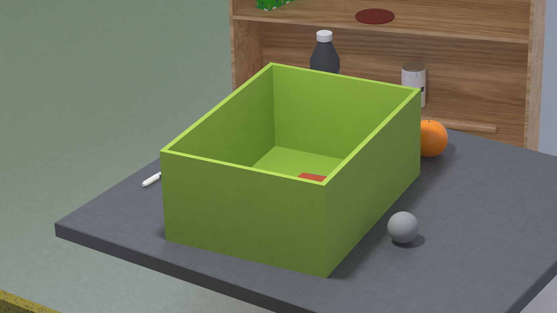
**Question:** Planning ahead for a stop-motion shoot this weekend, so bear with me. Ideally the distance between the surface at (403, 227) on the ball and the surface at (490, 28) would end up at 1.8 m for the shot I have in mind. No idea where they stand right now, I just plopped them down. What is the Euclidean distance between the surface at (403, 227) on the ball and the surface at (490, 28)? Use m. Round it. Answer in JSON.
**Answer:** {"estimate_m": 1.5}

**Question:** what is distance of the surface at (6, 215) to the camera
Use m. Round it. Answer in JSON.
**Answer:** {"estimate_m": 4.5}

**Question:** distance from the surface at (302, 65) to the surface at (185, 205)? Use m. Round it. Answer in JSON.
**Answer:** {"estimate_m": 1.9}

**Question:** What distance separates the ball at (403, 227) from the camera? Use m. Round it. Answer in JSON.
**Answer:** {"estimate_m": 2.6}

